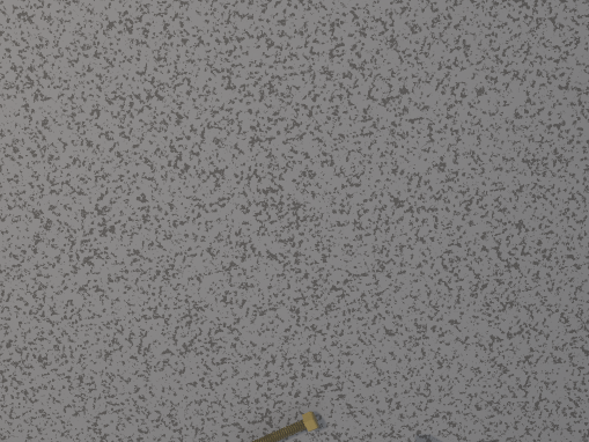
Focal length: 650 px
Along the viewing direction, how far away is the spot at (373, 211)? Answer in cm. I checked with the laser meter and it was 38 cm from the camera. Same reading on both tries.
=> 38 cm.
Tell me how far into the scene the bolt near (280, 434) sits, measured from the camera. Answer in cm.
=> 39.2 cm.
